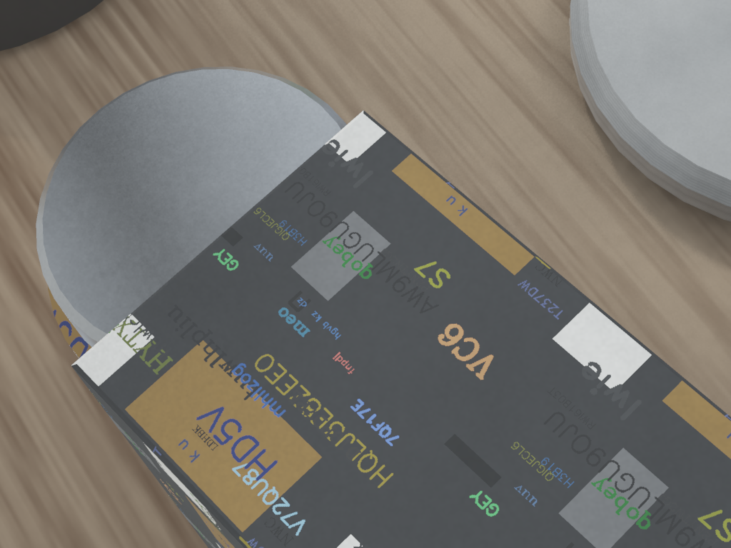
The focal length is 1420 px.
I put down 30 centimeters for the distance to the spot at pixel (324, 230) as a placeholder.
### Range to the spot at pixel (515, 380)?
Depth: 20.8 centimeters.

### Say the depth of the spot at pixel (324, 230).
Around 22.2 centimeters.

